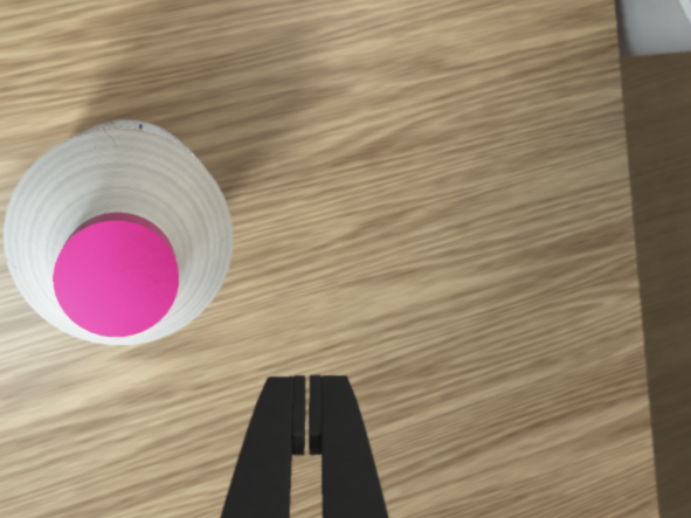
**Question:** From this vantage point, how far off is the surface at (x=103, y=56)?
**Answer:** 29.8 cm.

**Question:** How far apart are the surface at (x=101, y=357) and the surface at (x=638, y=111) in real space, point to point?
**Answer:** 103.8 cm.

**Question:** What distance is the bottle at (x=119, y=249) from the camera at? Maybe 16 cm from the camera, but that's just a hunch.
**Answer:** 16.4 cm.

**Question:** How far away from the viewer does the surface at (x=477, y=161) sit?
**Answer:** 36.2 cm.

